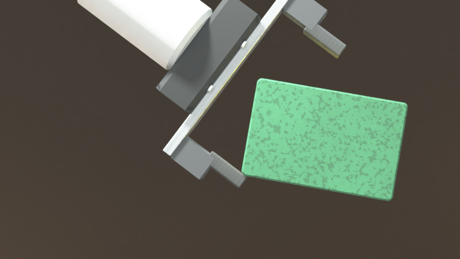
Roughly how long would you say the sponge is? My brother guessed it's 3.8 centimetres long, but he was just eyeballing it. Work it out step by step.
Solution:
Distance ≈ 58.8 cm
Edges: (249, 126), (400, 152)
Apparent size = sqrt((400 - 249)^2 + (152 - 126)^2) = 153 px
Focal length ≈ 980 px
Real size = distance * apparent size / focal length = 58.8 * 153 / 980 = 9.2 cm
